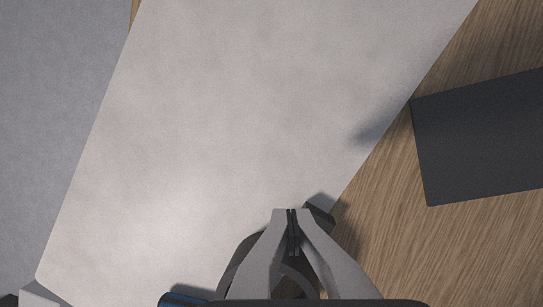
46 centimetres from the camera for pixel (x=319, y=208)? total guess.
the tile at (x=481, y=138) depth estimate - 17.7 centimetres.
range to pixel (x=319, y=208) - 20.9 centimetres.
